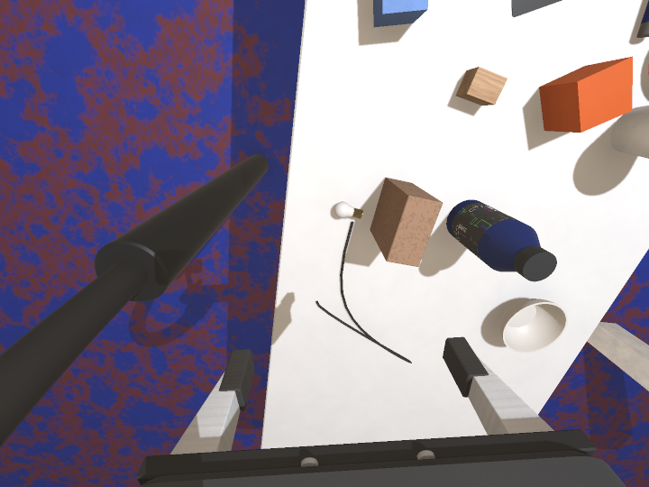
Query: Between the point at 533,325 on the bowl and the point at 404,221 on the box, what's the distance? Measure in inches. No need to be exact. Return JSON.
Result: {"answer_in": 13}
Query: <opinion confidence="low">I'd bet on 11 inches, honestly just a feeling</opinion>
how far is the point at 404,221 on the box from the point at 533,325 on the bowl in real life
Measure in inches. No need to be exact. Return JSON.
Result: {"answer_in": 13}
